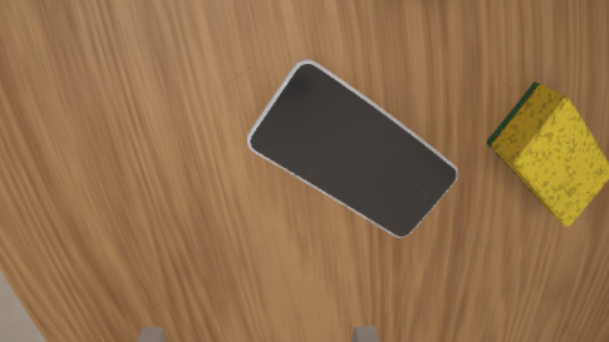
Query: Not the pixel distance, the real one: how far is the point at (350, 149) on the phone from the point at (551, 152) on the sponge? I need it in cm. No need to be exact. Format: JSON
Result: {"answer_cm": 14}
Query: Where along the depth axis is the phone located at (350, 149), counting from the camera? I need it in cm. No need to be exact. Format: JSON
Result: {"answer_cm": 27}
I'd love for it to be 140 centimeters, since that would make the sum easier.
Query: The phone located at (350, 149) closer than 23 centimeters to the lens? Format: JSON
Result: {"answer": false}
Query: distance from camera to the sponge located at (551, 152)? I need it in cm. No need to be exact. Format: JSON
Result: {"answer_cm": 25}
